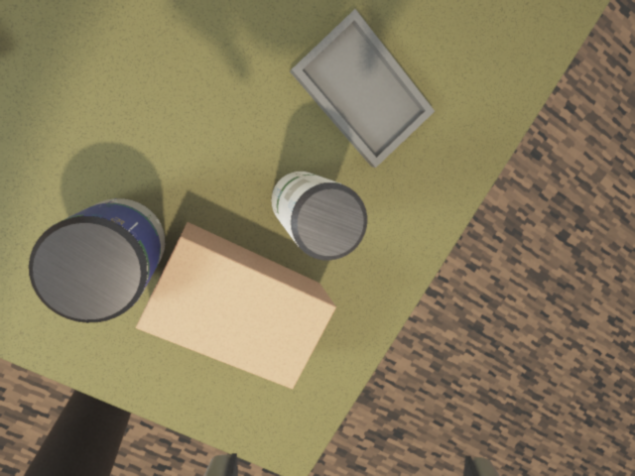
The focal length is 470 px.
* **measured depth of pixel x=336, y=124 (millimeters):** 428
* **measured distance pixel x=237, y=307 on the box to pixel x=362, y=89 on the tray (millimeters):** 224
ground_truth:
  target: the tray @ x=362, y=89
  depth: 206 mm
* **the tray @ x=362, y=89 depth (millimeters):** 206
